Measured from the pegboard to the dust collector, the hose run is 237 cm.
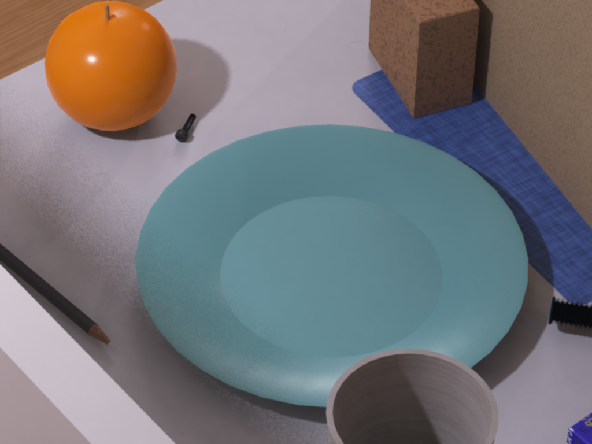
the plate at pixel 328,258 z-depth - 120 cm.
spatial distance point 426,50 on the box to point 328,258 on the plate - 14 cm.
